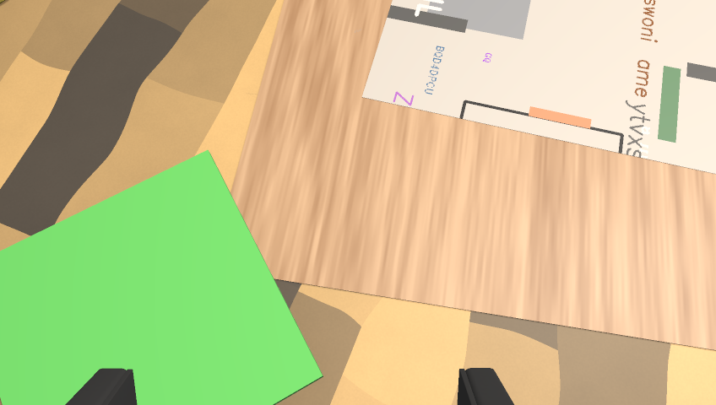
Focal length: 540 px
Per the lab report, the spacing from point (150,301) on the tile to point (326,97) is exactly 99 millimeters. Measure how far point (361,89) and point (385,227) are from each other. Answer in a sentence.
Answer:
A straight line from point (361,89) to point (385,227) would be 58 millimeters long.
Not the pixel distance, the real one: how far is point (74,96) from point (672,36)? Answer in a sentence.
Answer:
Measured in 3D, the distance from point (74,96) to point (672,36) is 242 millimeters.
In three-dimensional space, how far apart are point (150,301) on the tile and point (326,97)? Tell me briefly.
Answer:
Straight-line distance, point (150,301) on the tile to point (326,97): 99 millimeters.
